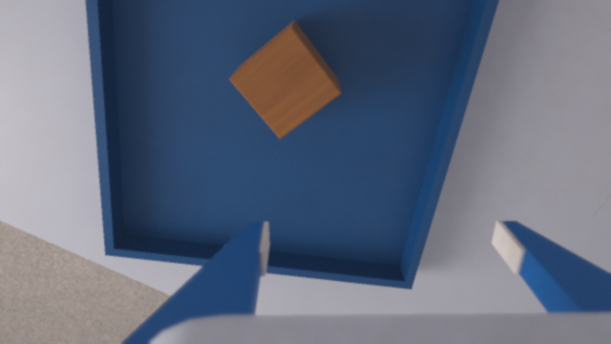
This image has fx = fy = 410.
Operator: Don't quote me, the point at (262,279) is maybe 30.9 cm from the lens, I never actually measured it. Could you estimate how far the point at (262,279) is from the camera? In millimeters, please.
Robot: The depth is 354 mm.
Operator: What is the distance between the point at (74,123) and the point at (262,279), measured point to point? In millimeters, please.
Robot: They're about 189 mm apart.
